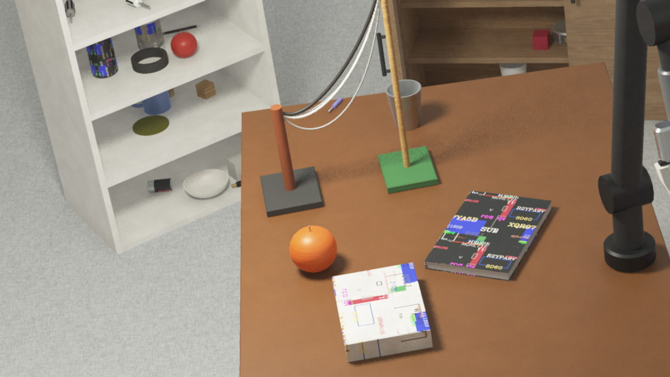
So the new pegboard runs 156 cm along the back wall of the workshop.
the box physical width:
14 cm
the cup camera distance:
355 cm
